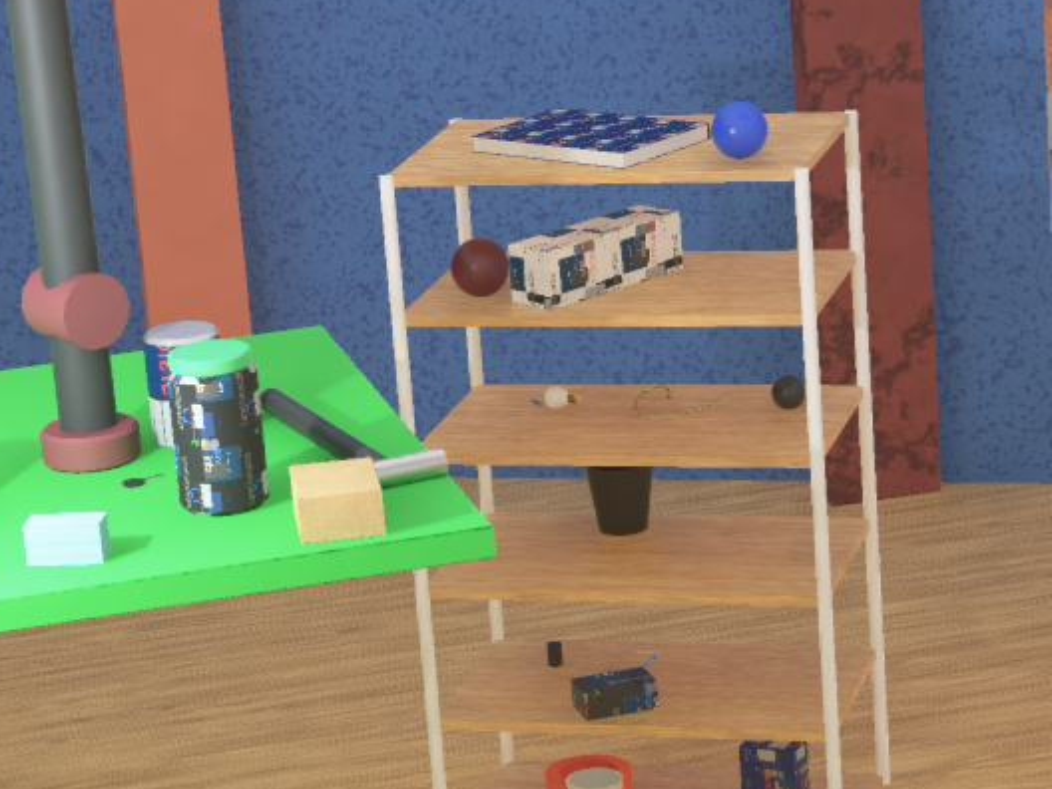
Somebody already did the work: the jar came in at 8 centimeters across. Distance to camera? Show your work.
Actual size ≈ 8.0 cm, as given
Edge pixels: (174, 432), (261, 423)
Size in pixels = √((261 - 174)² + (432 - 423)²) = 87 px
Focal length ≈ 3900 px
Distance = focal length · actual size / size in pixels = 3900 · 8.0 / 87 = 358.6 cm
